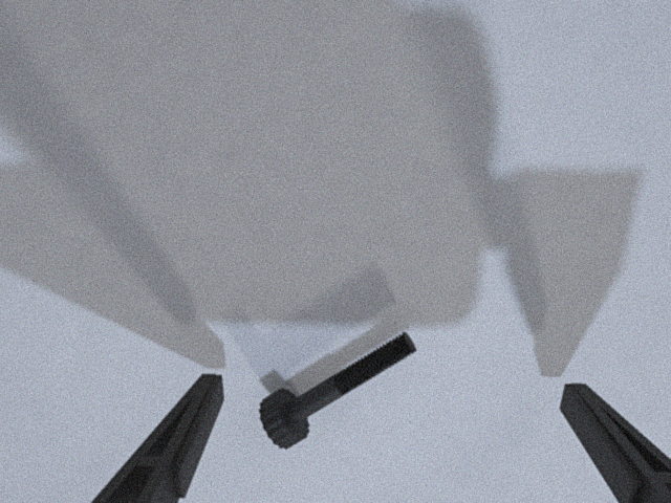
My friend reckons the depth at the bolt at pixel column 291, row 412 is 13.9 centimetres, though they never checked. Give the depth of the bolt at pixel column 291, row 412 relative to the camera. about 11.8 centimetres
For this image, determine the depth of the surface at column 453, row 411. about 12.7 centimetres
